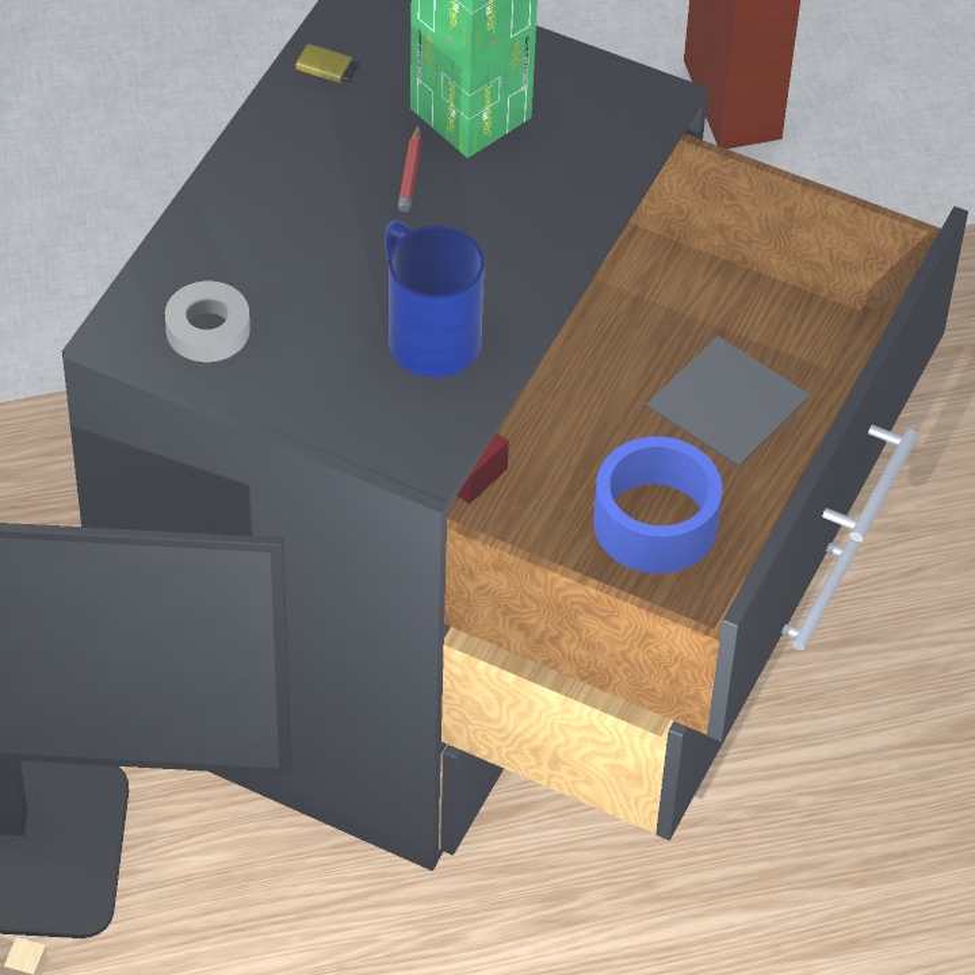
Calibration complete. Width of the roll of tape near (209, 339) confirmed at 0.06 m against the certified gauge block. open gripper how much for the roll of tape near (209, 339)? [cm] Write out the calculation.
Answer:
Real span ≈ 6.0 cm (given)
No estimate is needed, so the answer is 6.0 cm.
